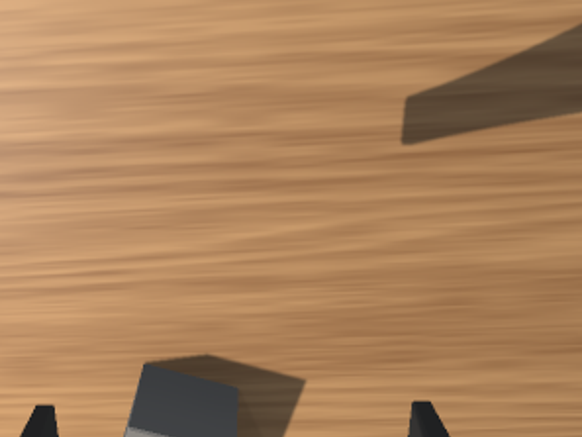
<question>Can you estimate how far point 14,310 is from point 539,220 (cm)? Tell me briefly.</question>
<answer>Taking depth into account, point 539,220 and point 14,310 are 21.8 cm apart.</answer>
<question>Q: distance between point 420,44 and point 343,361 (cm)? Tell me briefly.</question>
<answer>Point 420,44 and point 343,361 are 13.4 cm apart.</answer>
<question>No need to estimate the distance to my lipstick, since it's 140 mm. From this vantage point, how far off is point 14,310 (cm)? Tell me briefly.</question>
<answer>The camera sees point 14,310 at a depth of 30 cm.</answer>
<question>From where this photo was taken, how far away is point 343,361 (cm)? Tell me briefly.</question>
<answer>Relative to the camera, point 343,361 sits at a depth of 31.6 cm.</answer>
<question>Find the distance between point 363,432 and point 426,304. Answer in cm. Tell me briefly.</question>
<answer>Taking depth into account, point 363,432 and point 426,304 are 7 cm apart.</answer>
